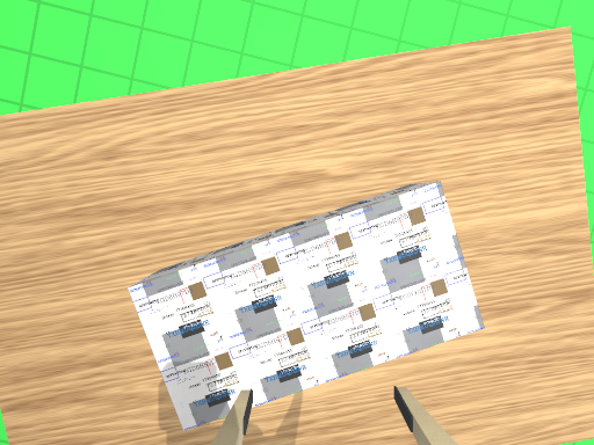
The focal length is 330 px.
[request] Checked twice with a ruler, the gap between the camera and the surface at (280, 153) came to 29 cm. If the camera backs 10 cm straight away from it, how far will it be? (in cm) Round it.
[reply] 39 cm.
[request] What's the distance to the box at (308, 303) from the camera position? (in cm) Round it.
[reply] 24 cm.
